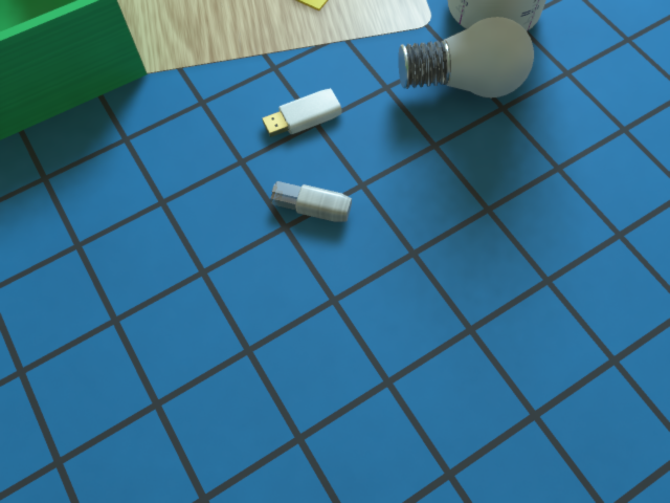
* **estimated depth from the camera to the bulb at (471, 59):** 13.9 in
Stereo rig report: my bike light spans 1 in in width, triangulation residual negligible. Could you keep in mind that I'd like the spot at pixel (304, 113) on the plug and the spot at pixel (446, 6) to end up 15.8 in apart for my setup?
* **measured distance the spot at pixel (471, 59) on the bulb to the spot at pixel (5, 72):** 10.1 in
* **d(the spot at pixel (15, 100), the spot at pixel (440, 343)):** 10.8 in
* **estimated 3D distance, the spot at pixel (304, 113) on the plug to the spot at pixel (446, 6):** 5.2 in
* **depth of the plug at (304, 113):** 14.6 in
